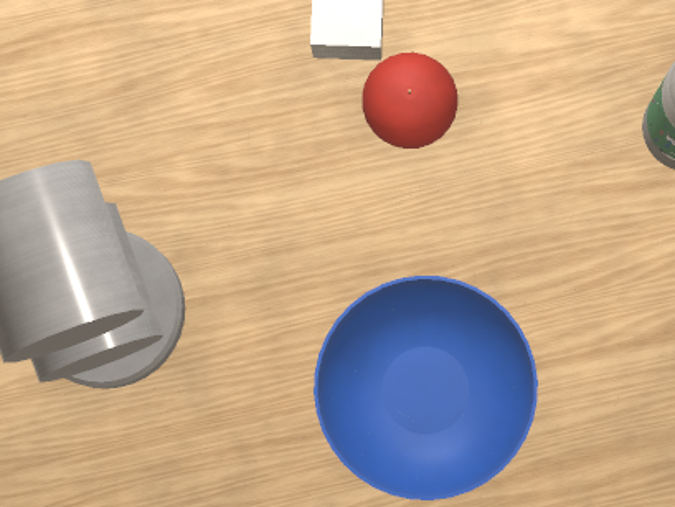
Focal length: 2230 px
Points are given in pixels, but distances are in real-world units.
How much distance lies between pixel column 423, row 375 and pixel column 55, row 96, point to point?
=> Close to 1.3 feet.
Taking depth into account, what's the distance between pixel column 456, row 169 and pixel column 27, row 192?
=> I'd say 1.7 feet.
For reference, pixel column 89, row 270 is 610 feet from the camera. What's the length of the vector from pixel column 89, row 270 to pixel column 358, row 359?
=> It's about 1.4 feet.
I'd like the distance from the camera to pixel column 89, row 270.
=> I think there's been a mix-up: it looks like 4.8 feet, not 610 feet.
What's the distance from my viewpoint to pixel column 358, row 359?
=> Looks like 6.1 feet.
